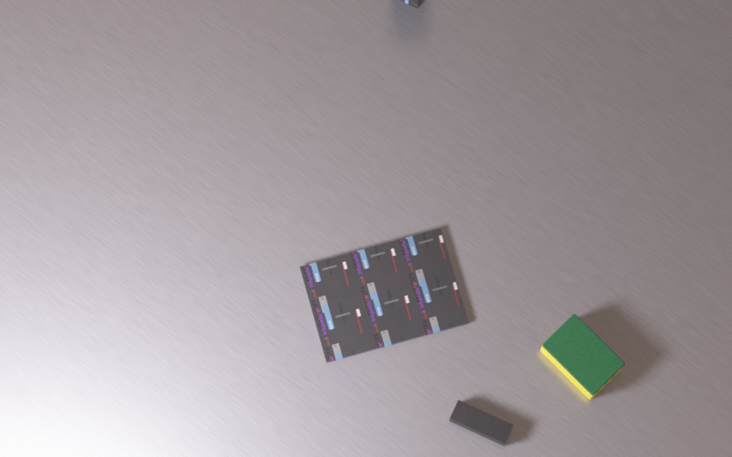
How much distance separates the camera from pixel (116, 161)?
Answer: 2.8 m
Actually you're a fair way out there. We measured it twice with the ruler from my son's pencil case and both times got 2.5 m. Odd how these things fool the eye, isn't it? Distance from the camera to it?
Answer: 2.5 m
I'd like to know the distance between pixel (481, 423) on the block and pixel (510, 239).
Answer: 0.2 m
